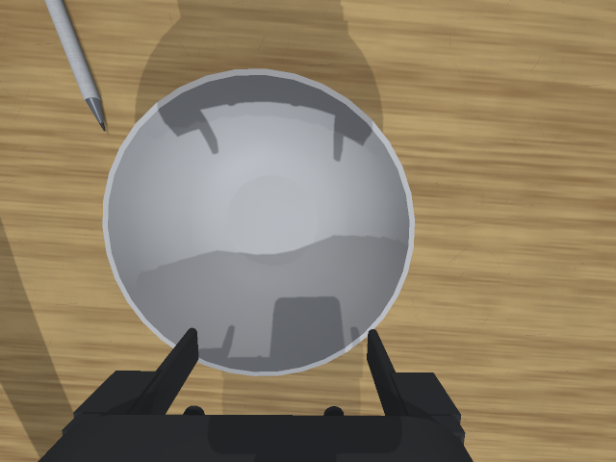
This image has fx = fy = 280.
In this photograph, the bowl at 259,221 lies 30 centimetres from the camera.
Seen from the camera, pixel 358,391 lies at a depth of 34.1 centimetres.
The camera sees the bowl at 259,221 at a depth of 30 centimetres.
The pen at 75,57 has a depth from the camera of 26.6 centimetres.
